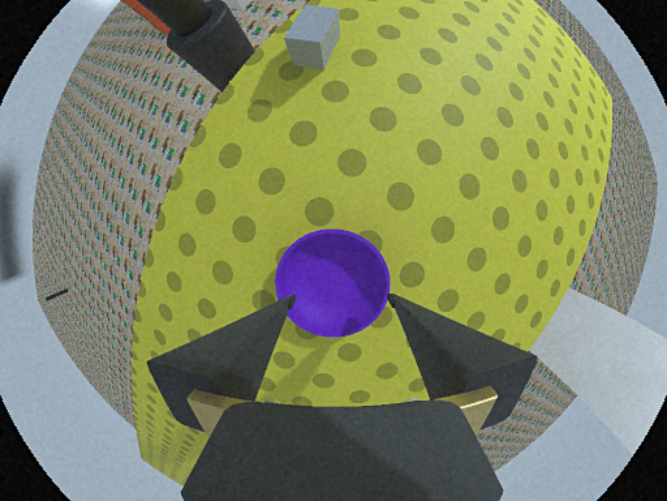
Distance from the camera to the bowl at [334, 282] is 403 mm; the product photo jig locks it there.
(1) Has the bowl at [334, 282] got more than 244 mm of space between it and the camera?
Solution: Yes
